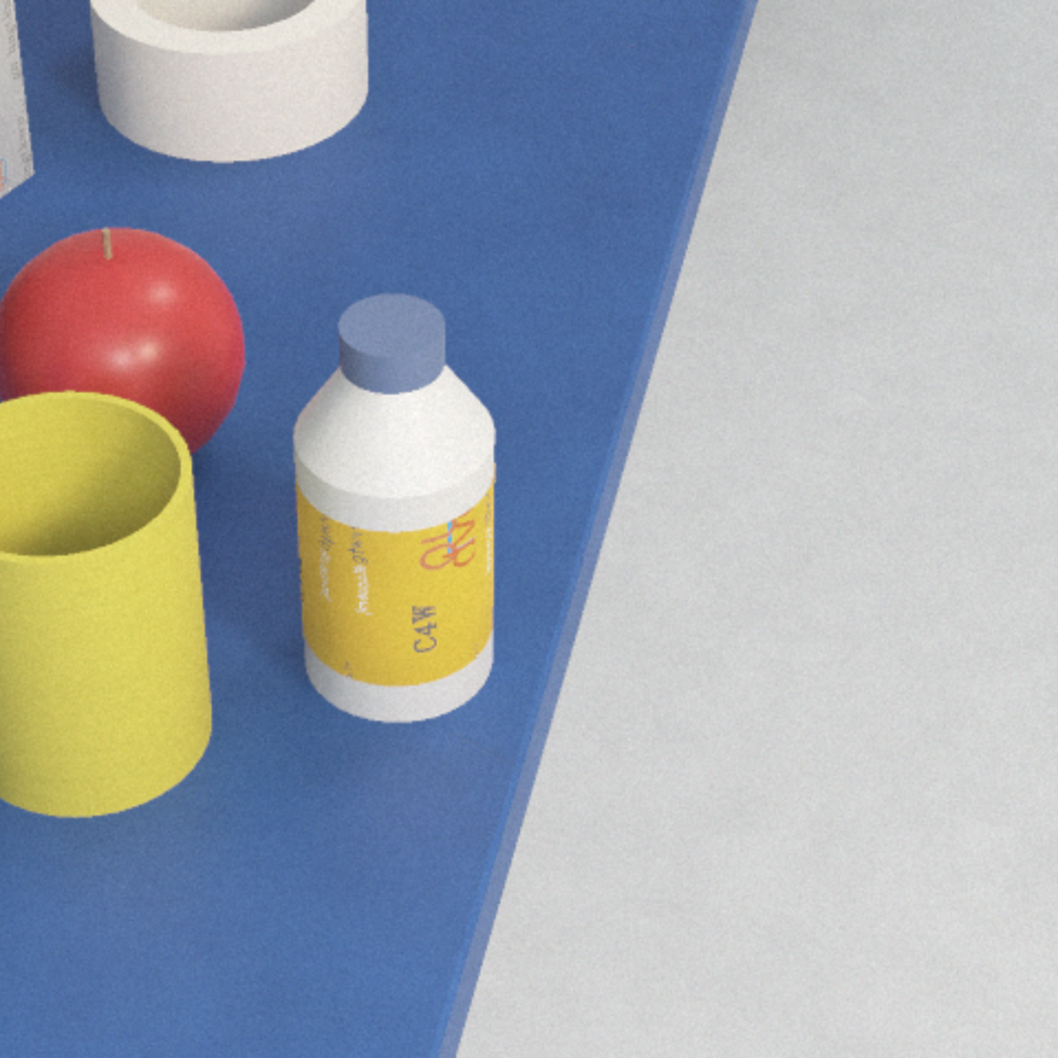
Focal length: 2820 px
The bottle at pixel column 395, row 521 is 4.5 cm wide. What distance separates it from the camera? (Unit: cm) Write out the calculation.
Real span ≈ 4.5 cm, as given
Edge pixels: (298, 508), (492, 508)
Span in pixels = 492 − 298 = 194 px
Depth = focal length × real span / span in pixels = 2820 × 4.5 / 194 = 65.4 cm
